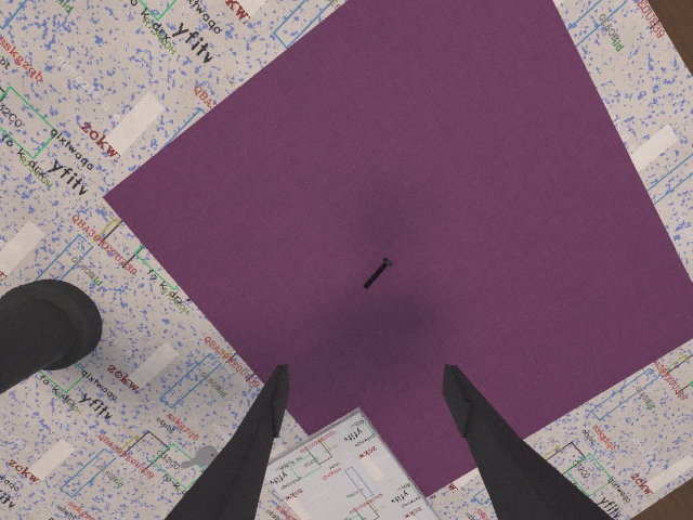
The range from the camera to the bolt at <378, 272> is 318 mm.
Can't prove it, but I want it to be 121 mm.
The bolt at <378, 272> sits 318 mm from the camera.
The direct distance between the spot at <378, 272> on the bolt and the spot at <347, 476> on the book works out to 239 mm.
